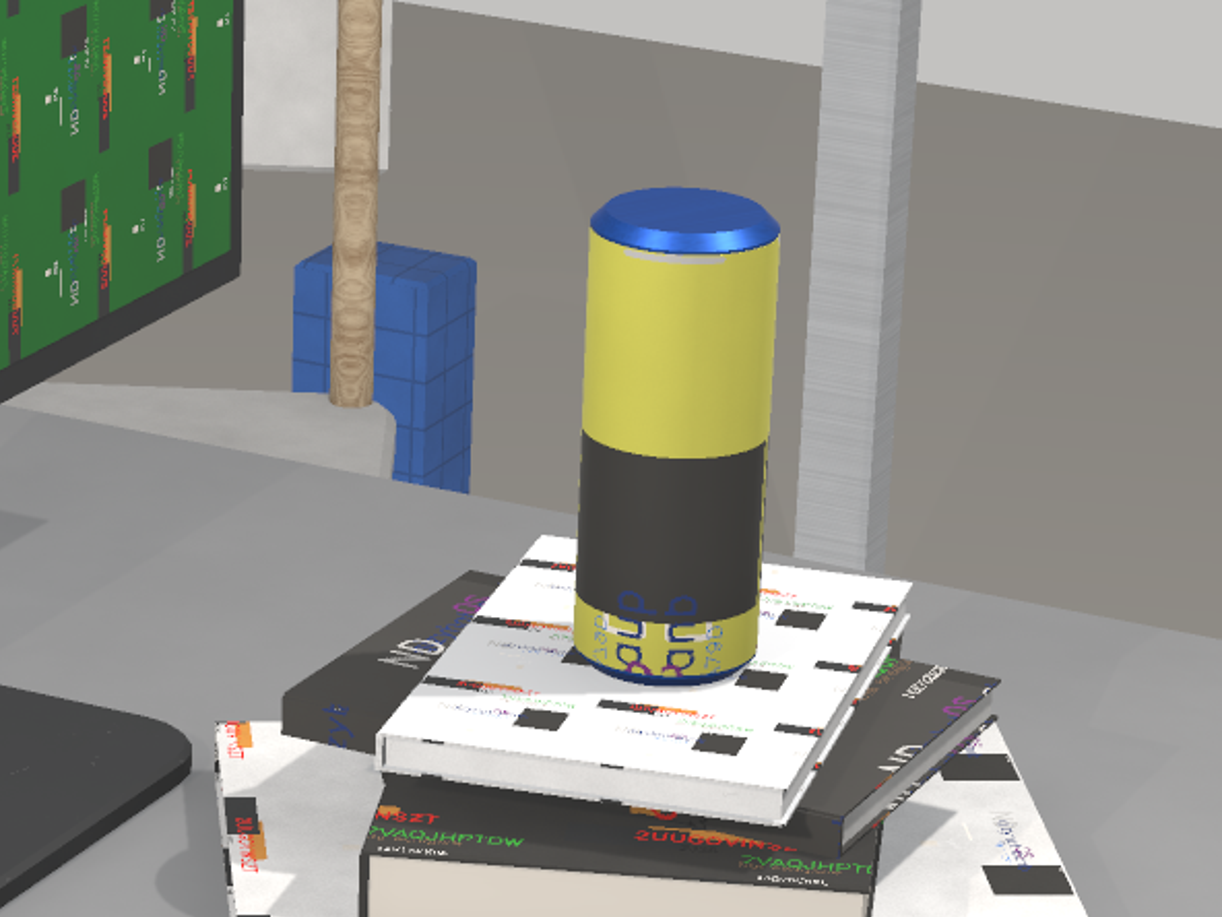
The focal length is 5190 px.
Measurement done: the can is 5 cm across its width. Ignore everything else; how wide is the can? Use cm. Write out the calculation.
Physical size = 5.0 cm (as stated)
Answer: 5.0 cm
